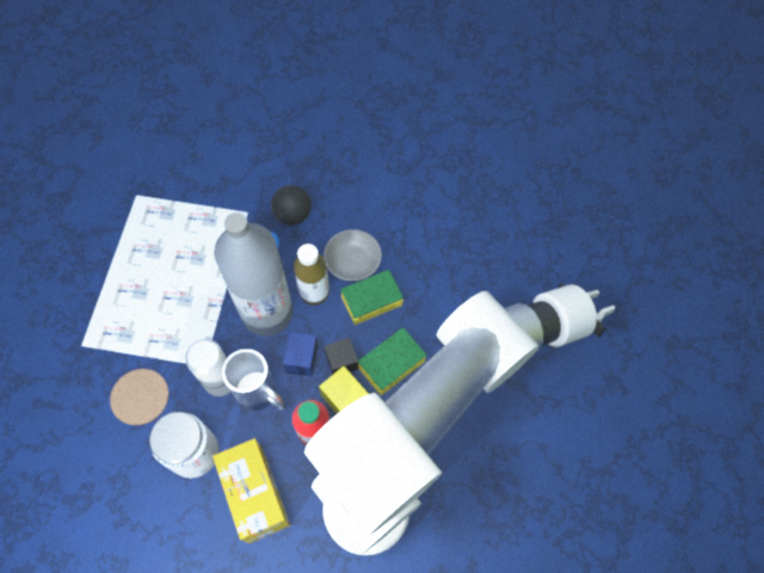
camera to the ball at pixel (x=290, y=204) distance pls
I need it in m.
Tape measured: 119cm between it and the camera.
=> It's 1.19m.
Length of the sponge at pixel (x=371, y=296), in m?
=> It's 0.093m long.
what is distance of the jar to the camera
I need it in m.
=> The depth is 0.969m.
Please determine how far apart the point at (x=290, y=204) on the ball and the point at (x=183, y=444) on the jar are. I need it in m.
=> Straight line: 0.442m.
